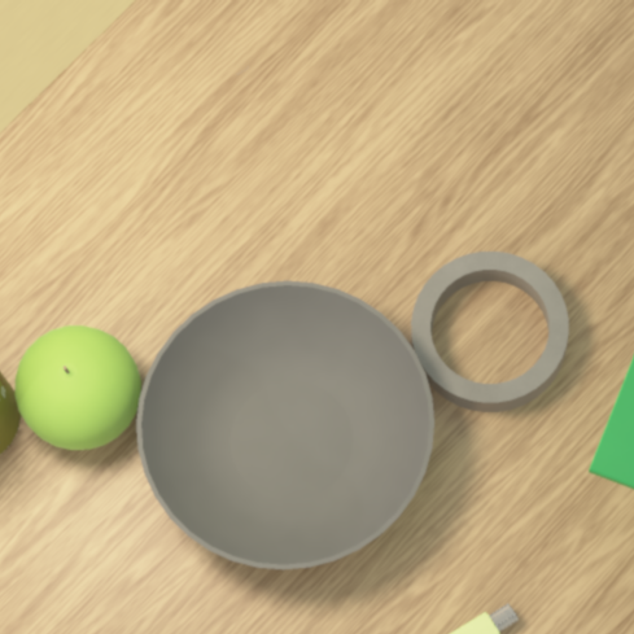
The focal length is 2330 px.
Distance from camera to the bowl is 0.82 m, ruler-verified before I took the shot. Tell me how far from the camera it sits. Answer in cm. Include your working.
Depth = 82.0 cm (your figure)
Answer: 82.0 cm
